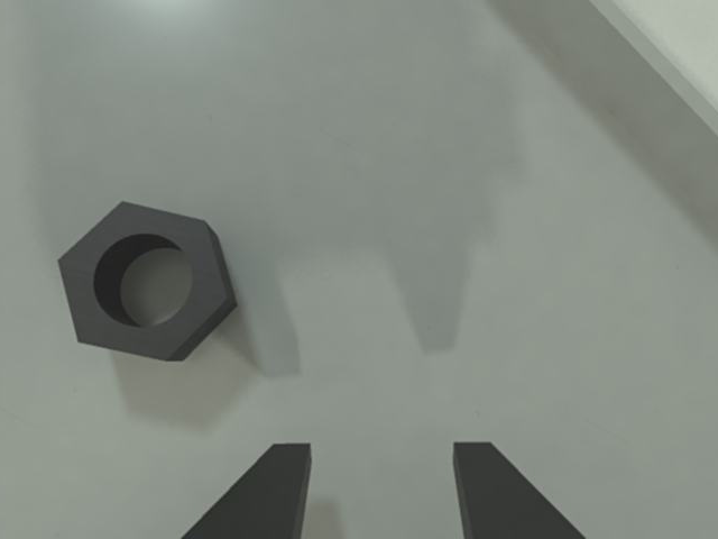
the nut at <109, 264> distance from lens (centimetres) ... 10.8
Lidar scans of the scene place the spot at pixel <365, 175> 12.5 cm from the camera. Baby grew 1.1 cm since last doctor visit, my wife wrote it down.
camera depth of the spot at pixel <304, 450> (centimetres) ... 10.1
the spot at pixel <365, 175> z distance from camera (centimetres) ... 12.5
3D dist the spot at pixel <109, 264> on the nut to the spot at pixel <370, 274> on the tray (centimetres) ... 5
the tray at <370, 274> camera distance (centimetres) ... 12.2
